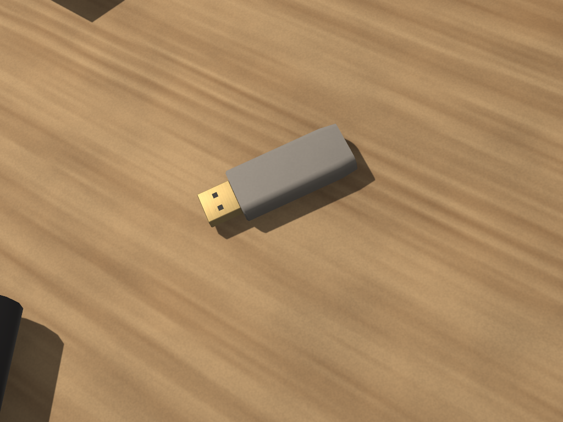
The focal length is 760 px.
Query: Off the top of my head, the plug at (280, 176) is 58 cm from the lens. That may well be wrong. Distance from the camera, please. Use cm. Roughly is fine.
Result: Around 26 cm.
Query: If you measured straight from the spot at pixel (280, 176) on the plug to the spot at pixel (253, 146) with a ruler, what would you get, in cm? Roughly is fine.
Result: Around 2 cm.
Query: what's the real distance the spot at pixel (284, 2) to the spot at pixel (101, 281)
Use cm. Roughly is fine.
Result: Around 13 cm.
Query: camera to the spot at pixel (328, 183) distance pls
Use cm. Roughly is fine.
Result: Around 26 cm.
